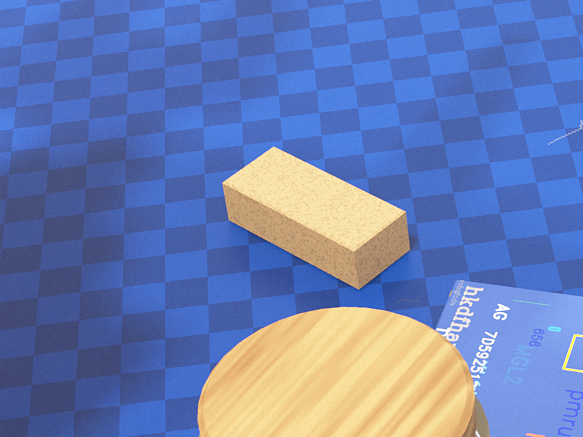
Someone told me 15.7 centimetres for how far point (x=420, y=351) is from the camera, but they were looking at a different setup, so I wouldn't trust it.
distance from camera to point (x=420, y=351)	58.1 centimetres
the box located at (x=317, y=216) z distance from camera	76.9 centimetres
